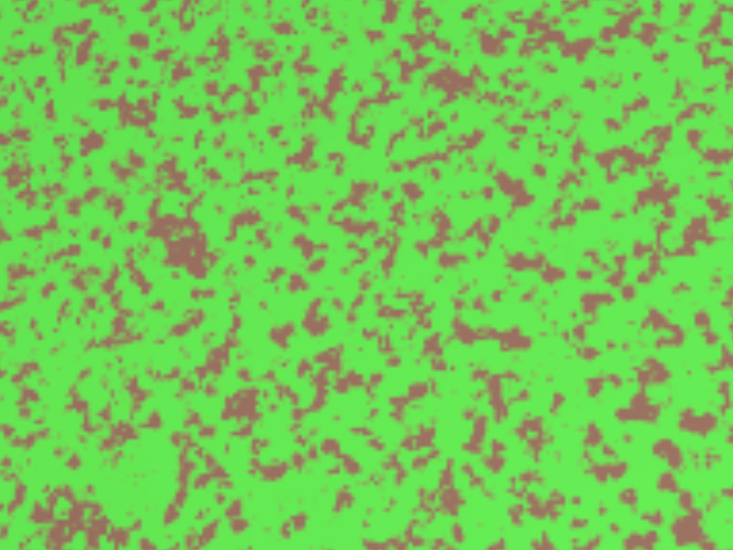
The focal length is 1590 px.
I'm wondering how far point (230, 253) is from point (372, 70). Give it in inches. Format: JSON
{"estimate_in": 1.2}

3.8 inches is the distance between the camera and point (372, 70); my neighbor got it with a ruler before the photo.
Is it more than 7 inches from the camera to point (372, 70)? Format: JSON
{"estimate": false}

